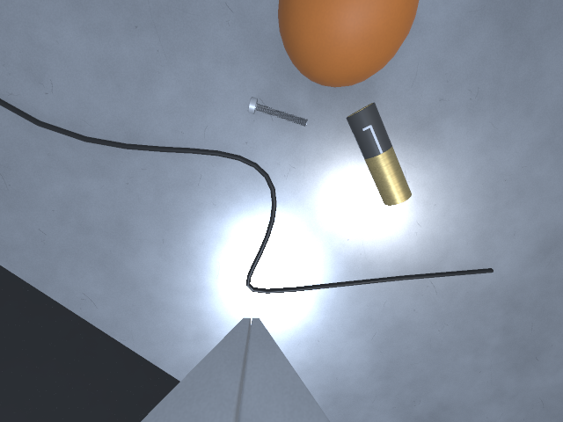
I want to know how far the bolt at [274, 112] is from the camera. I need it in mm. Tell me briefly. That's 144mm.
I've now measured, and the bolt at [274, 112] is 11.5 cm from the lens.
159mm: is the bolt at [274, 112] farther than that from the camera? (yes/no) No
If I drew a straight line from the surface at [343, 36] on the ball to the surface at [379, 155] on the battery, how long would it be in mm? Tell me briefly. It comes to 57mm.
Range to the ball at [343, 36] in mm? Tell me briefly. 74mm from the camera.
